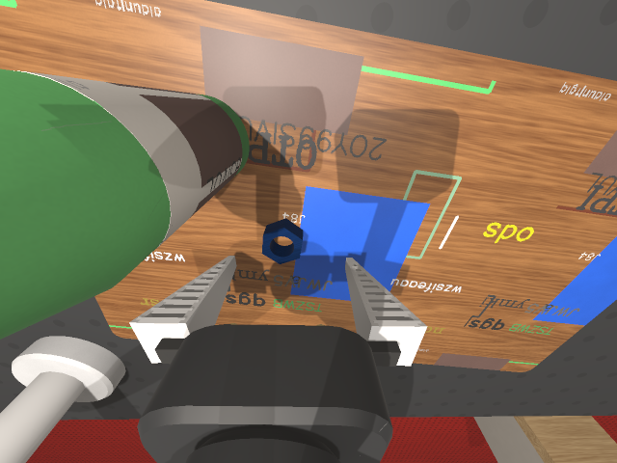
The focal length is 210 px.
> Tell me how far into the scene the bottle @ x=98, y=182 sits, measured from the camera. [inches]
1.4
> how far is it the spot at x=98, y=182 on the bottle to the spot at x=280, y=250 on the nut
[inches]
4.7
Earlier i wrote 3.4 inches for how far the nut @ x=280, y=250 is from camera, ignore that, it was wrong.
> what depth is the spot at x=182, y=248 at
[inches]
6.3
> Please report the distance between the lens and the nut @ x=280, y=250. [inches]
6
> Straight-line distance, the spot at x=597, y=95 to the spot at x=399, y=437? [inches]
108.1
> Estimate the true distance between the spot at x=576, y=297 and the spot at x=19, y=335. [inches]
20.3
